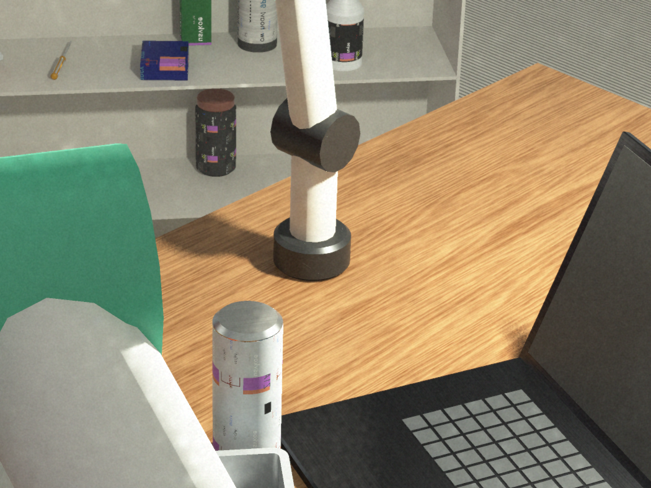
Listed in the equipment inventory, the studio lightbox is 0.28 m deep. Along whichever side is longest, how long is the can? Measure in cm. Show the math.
Distance from the camera ~ 138.1 cm
Endpoints: (247, 301), (247, 448)
Apparent size = 448 - 301 = 147 px
Focal length ~ 1820 px
Real size = distance from the camera * apparent size / focal length = 138.1 * 147 / 1820 = 11.2 cm
